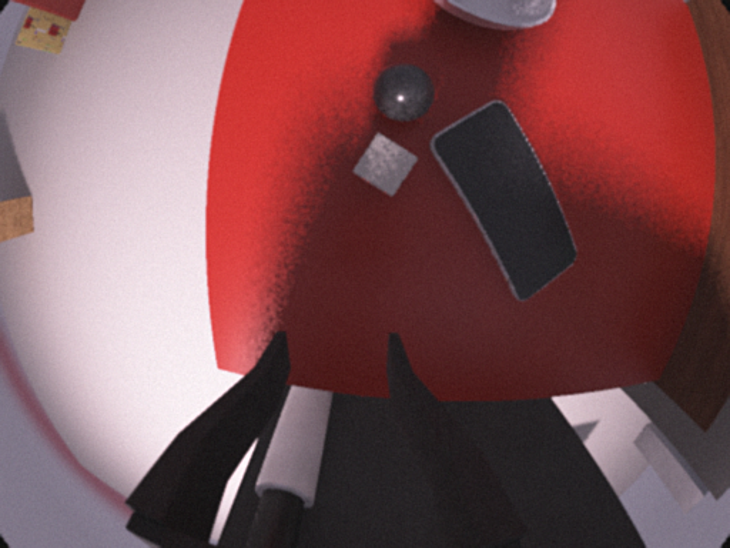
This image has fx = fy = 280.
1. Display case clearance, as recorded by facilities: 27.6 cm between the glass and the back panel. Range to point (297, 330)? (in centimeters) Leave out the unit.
23.9
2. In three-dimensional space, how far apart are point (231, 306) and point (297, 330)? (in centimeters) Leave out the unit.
6.5
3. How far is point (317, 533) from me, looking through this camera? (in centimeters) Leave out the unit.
27.1
